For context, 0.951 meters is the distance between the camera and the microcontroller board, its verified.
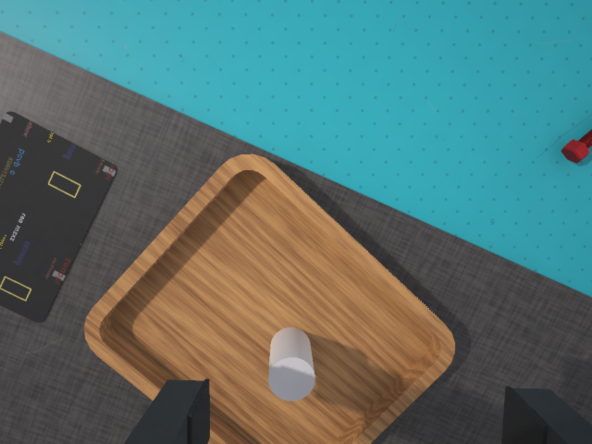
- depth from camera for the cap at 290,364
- Approx. 0.17 meters.
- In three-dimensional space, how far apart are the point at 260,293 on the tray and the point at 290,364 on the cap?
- Approx. 0.04 meters.
